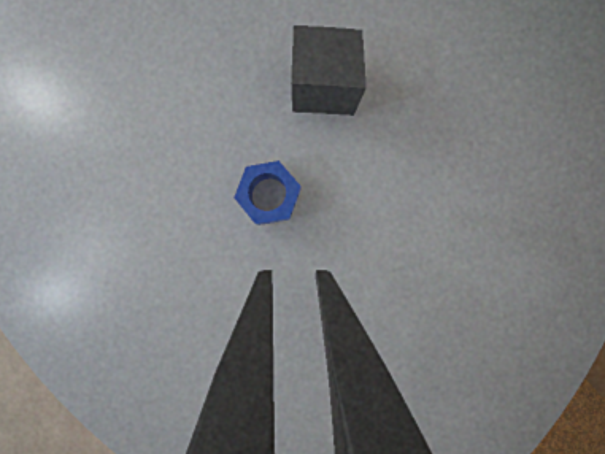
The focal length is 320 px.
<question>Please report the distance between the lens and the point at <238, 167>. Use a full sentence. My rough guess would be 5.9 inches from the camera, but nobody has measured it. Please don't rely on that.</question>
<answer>The camera sees the point at <238, 167> at a depth of 7.4 inches.</answer>
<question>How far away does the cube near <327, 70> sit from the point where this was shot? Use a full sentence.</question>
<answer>In camera coordinates, the cube near <327, 70> has a depth of 6 inches.</answer>
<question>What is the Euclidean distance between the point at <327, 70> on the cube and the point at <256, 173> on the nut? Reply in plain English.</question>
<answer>Straight-line distance, the point at <327, 70> on the cube to the point at <256, 173> on the nut: 2.7 inches.</answer>
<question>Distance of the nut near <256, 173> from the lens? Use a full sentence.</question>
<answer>The z-distance from the camera to the nut near <256, 173> is 6.7 inches.</answer>
